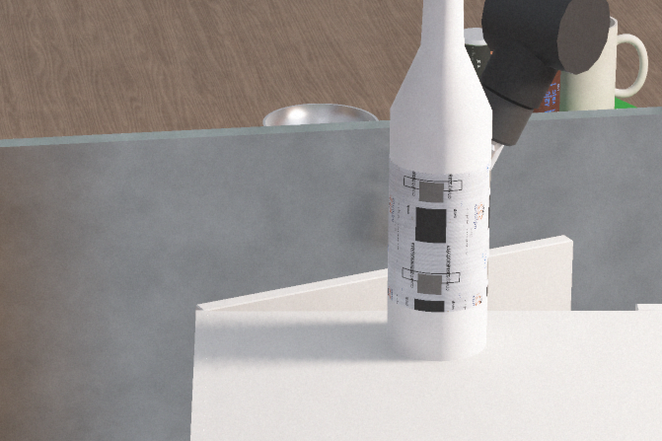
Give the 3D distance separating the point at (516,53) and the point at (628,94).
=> 3.1 feet
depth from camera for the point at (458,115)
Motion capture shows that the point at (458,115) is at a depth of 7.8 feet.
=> 7.8 feet
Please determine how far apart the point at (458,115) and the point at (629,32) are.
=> 13.4 feet
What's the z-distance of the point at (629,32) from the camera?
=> 21 feet
